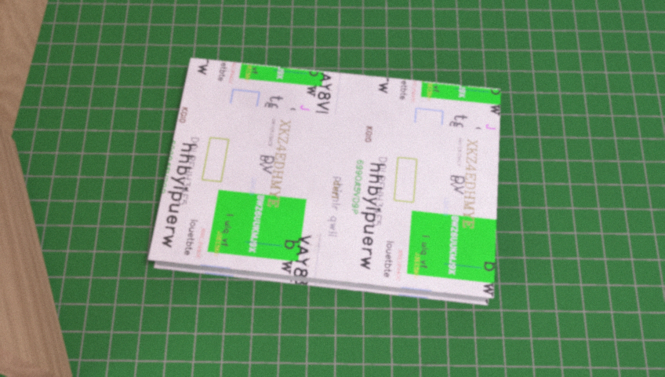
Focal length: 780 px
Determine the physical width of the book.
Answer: 131 millimetres
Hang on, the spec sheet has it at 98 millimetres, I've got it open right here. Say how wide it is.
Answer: 98 millimetres
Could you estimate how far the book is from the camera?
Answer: 335 millimetres
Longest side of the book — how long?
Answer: 143 millimetres
